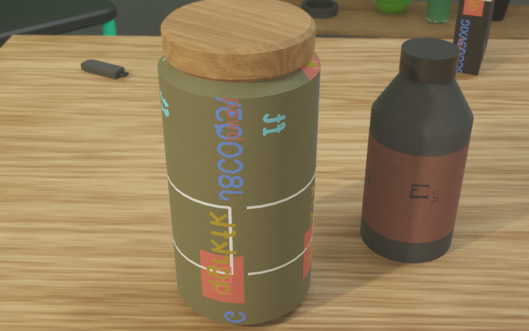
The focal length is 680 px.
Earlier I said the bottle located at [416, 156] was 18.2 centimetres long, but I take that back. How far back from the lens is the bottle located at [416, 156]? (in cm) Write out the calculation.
Real span ~ 12.8 cm
Opposite edges: (397, 261), (435, 38)
Span in the image = sqrt((435 - 397)**2 + (261 - 38)**2) = 226 px
Distance = focal length * real span / span in the image = 680 * 12.8 / 226 = 38.5 cm
